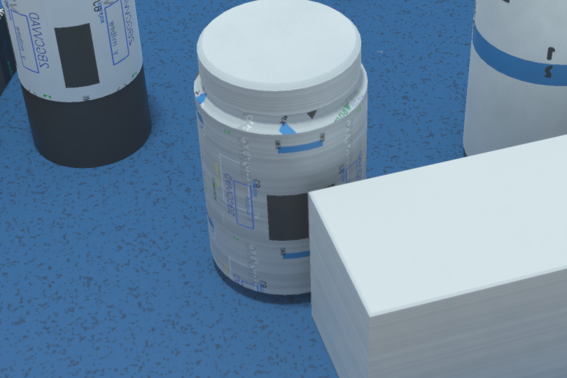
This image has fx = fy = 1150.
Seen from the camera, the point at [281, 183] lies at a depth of 44.2 cm.
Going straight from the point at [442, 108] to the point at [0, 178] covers 22.4 cm.
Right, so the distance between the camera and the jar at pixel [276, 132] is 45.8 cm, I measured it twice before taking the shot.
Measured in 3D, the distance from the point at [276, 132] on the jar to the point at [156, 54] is 24.1 cm.
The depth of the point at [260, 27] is 47.9 cm.
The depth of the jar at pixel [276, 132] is 45.8 cm.
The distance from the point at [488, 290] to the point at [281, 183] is 10.1 cm.
